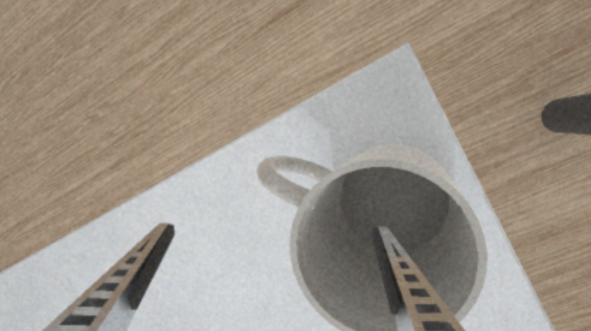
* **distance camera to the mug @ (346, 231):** 23.9cm
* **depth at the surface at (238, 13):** 117.1cm
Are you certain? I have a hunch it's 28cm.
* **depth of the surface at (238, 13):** 117.1cm
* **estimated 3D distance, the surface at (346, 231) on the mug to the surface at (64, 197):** 156.7cm
